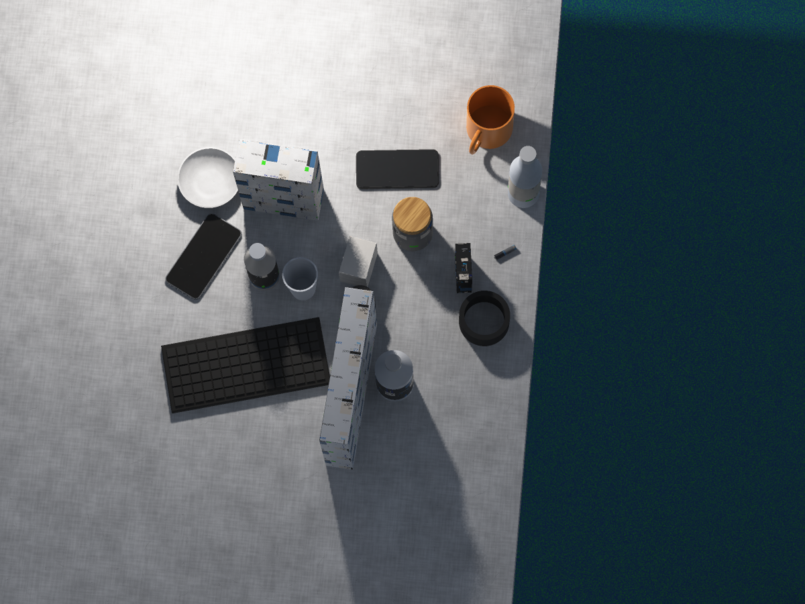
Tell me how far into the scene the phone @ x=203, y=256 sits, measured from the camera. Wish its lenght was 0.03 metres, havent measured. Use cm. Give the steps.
True size ≈ 15.9 cm
Endpoints: (180, 290), (227, 221)
Apparent size = √((227 - 180)² + (290 - 221)²) = 83 px
Focal length ≈ 2230 px
Distance = focal length × true size / apparent size = 2230 × 15.9 / 83 = 427.2 cm
